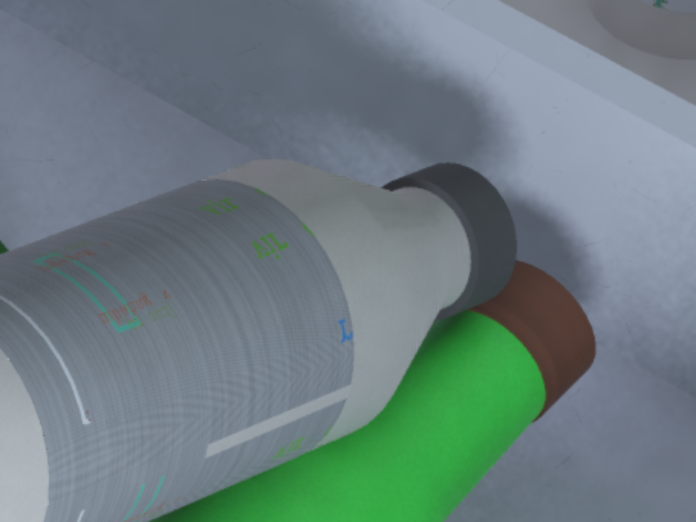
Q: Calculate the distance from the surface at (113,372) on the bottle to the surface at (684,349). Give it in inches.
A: It comes to 7.8 inches.
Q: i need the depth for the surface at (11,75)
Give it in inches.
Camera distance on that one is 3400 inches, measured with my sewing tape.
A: I think there's been a mix-up: it looks like 55.7 inches, not 3400 inches.
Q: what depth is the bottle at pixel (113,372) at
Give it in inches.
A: 46.6 inches, roughly.
